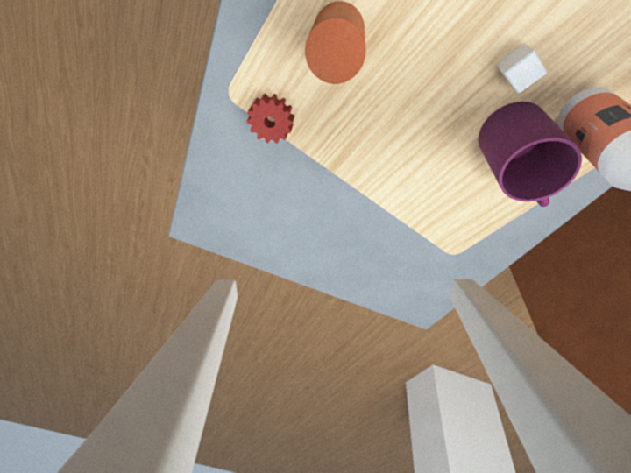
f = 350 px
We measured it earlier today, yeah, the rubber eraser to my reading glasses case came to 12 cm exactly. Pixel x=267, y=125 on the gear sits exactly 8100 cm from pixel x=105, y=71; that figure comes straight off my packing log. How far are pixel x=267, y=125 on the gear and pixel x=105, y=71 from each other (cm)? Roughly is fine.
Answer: 8100 cm can't be right. It looks like about 89 cm.
